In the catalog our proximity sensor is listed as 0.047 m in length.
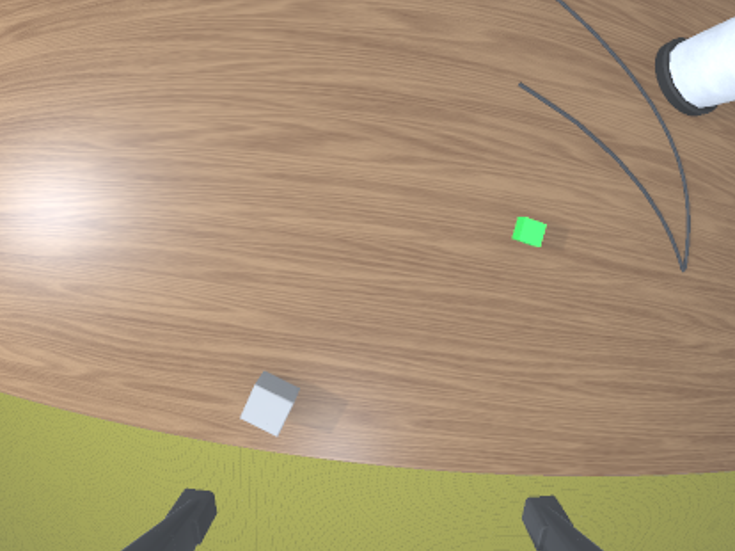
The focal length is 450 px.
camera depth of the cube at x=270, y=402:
0.399 m.
